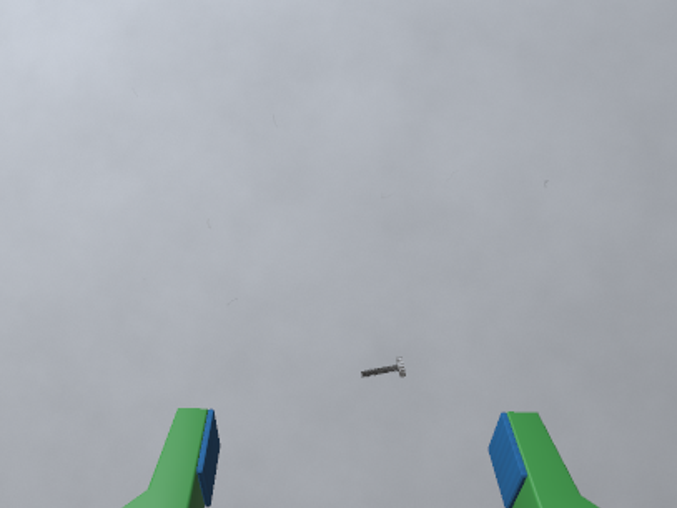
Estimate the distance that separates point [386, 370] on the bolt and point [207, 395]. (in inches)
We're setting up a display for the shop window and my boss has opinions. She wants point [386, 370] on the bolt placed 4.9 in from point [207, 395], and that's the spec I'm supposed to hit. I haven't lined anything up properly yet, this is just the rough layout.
3.6 in
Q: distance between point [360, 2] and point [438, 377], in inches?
7.8 in
